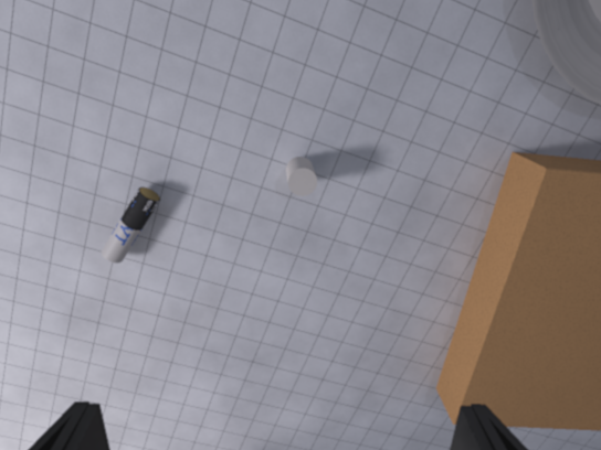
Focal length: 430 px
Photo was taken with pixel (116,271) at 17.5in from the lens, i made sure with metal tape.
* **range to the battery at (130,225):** 15.8in
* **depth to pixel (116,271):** 17.5in
